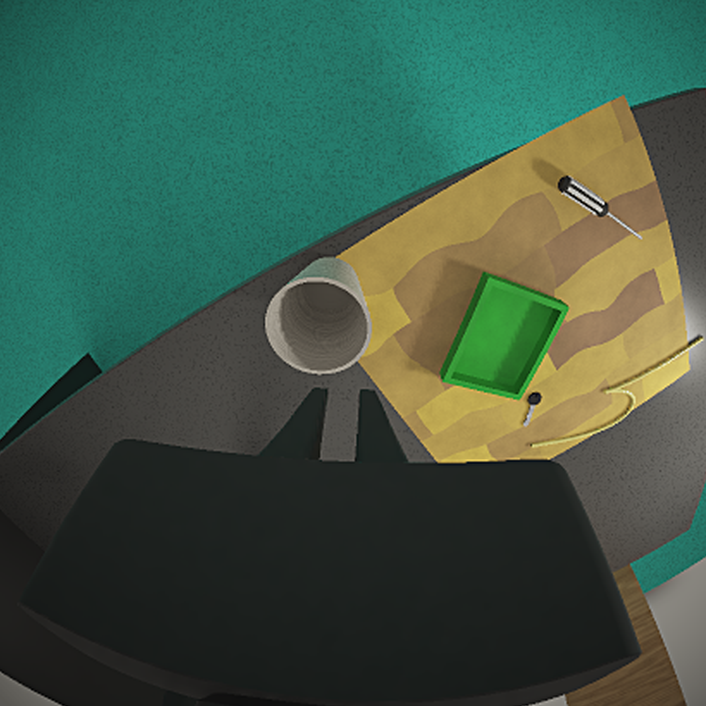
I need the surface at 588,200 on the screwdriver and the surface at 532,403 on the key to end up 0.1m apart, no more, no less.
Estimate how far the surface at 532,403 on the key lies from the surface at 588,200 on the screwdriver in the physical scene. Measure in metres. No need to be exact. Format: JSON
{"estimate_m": 0.24}
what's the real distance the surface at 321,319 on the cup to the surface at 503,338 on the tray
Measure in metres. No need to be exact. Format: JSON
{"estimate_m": 0.19}
